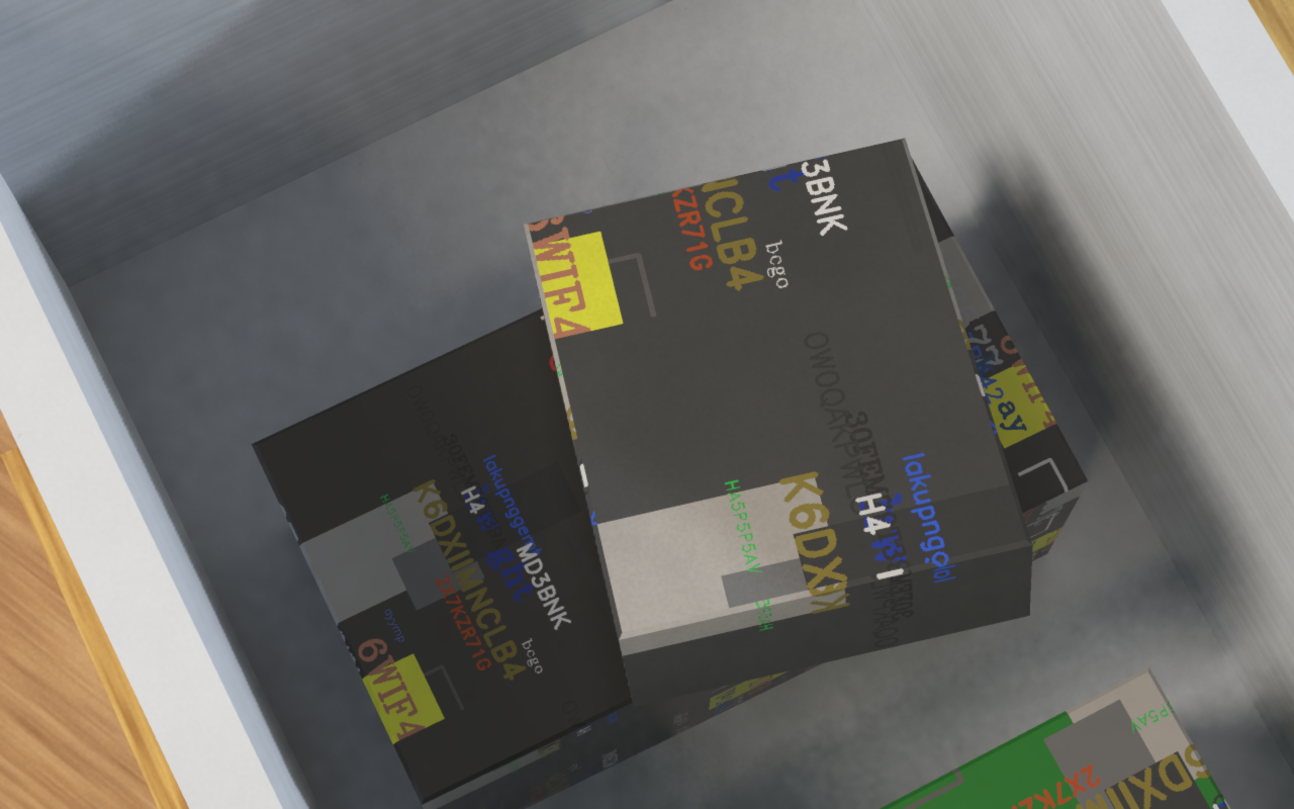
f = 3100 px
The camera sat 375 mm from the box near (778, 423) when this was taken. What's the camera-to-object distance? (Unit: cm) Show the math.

Distance from the camera = 37.5 cm, as given
No estimate is needed, so the answer is 37.5 cm.
